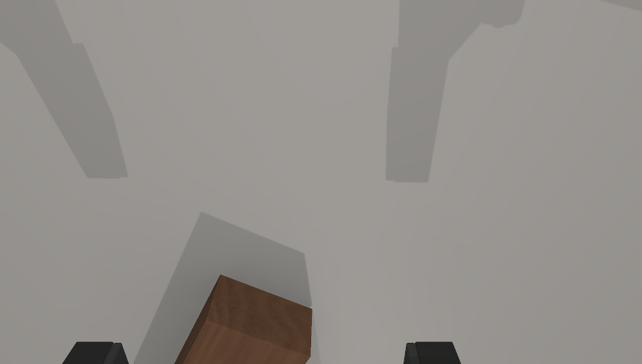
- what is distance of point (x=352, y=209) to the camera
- 12.3 cm.
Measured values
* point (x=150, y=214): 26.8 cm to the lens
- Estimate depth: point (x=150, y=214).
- 26.8 cm.
